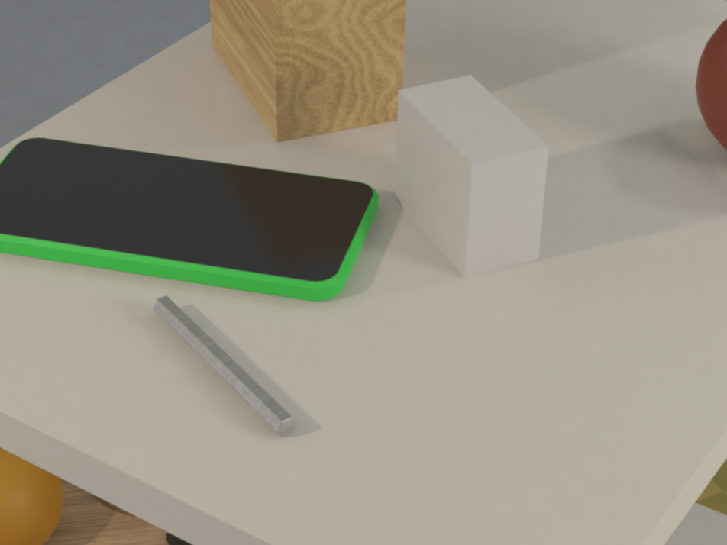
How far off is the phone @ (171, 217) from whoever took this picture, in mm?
589 millimeters
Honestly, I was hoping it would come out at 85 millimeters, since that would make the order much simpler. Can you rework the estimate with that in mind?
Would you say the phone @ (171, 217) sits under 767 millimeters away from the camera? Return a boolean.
true
